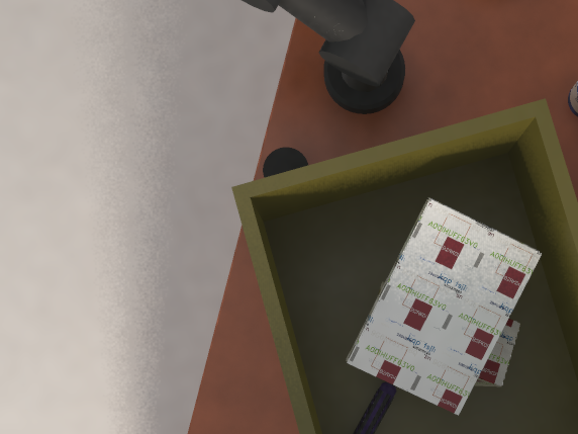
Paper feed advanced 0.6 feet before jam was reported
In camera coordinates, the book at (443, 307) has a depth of 4 feet.
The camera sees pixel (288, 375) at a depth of 4 feet.
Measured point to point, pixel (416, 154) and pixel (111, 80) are 3 feet apart.
